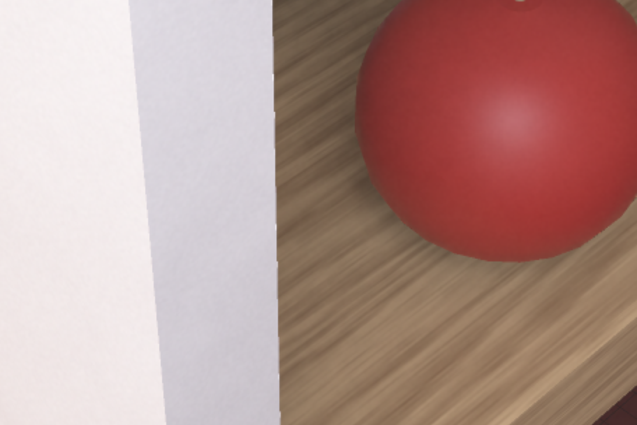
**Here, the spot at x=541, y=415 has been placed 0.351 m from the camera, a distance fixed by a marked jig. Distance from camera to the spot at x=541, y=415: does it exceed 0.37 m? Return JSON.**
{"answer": false}

